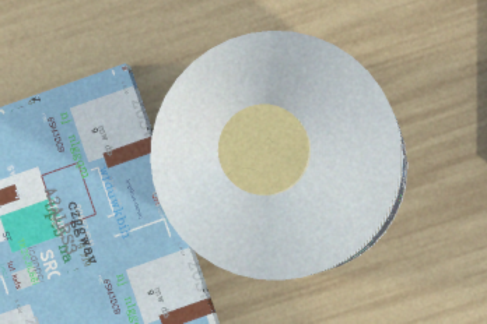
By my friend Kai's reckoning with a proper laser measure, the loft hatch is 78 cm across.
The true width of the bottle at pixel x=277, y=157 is 8.6 cm.
